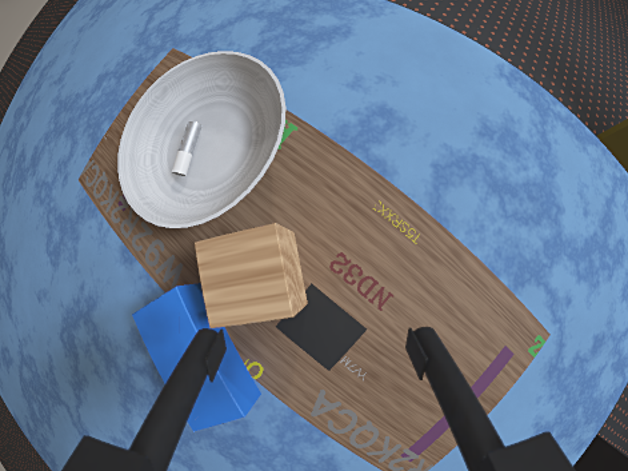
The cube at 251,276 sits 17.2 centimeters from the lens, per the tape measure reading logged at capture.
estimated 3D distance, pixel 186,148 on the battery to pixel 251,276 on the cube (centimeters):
14.3
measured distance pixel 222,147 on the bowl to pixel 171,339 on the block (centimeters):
16.9
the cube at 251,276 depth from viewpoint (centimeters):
17.2
